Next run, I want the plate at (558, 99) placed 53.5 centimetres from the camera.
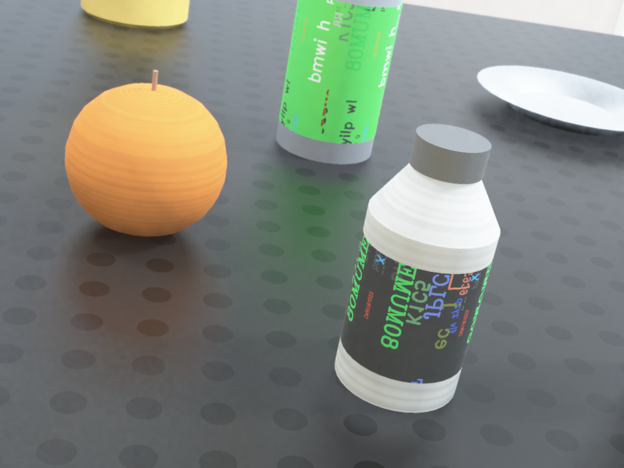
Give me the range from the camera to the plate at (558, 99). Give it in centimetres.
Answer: Roughly 85.8 cm.
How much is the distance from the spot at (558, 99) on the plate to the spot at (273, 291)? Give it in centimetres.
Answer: Close to 49.3 cm.
